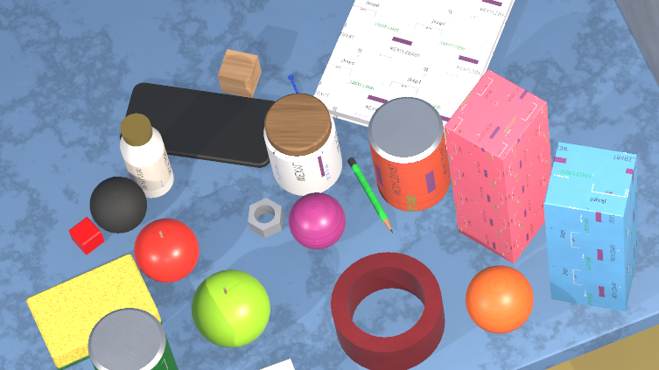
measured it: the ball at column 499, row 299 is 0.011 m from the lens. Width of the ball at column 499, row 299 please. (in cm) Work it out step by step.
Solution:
0.011 m can't be right, so I'll go by the picture.
Depth ≈ 281.1 cm
Edge pixels: (466, 299), (533, 299)
Apparent size = 533 - 466 = 67 px
Focal length ≈ 2910 px
Actual size = depth · apparent size / focal length = 281.1 · 67 / 2910 = 6.5 cm
